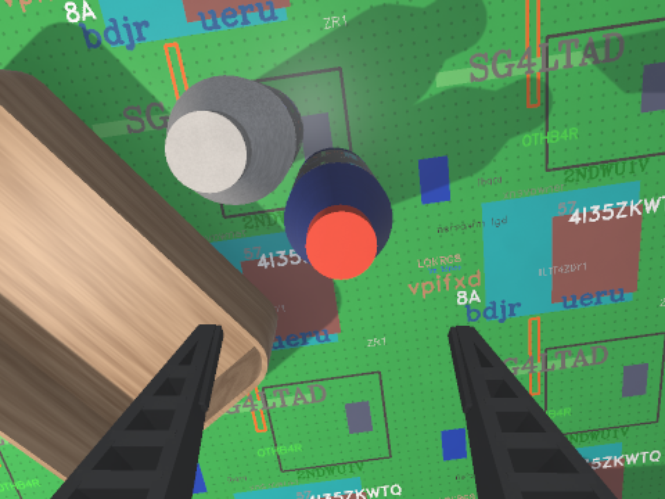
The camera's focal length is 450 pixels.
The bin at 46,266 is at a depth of 0.335 metres.
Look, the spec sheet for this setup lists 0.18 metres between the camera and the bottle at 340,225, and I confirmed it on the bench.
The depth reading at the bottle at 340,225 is 0.18 metres.
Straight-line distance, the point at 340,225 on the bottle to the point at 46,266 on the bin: 0.257 metres.
